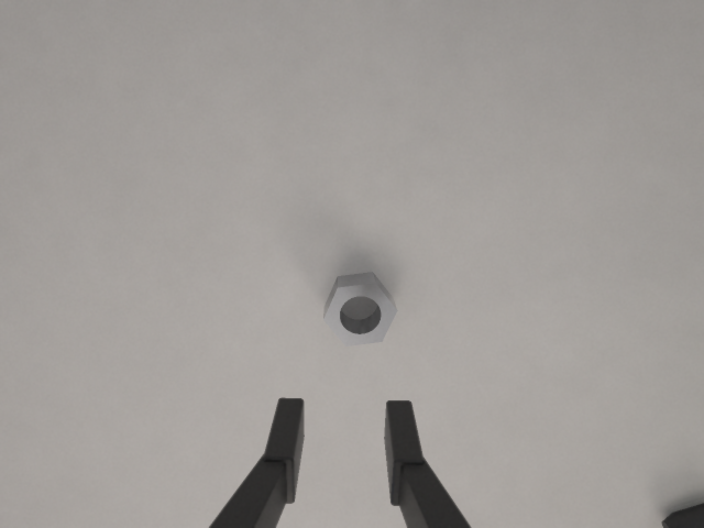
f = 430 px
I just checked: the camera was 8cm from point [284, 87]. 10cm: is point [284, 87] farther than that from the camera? No.
